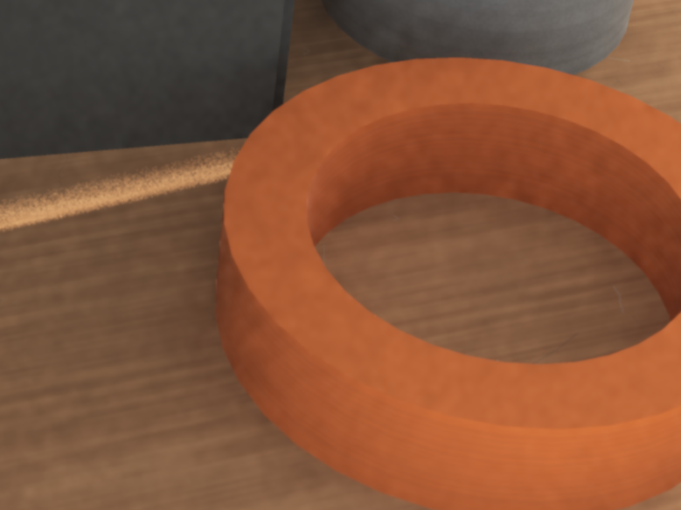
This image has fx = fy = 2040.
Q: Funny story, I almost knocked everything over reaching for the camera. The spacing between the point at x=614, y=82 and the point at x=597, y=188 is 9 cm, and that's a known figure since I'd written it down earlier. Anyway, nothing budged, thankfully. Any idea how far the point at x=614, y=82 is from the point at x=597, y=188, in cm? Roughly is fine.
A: The answer is 9 cm.
